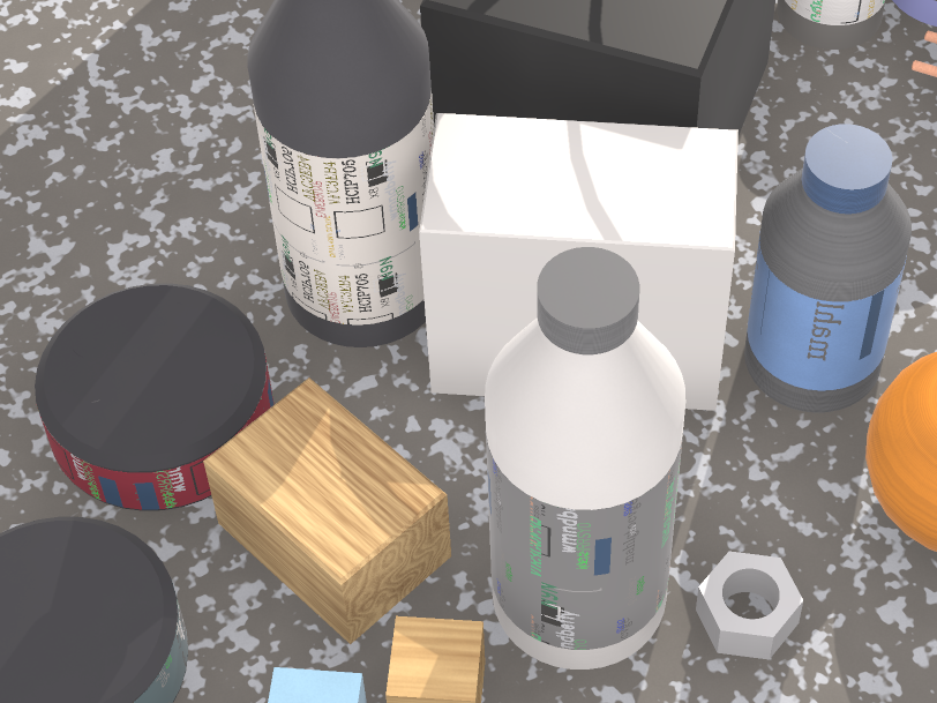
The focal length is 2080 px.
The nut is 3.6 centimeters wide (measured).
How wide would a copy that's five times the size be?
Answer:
18 centimeters
